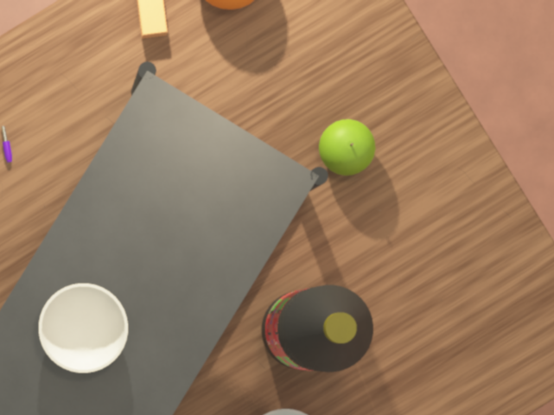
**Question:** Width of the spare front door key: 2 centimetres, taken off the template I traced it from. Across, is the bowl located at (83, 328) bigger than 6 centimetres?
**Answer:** yes

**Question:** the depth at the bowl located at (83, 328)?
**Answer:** 210 centimetres

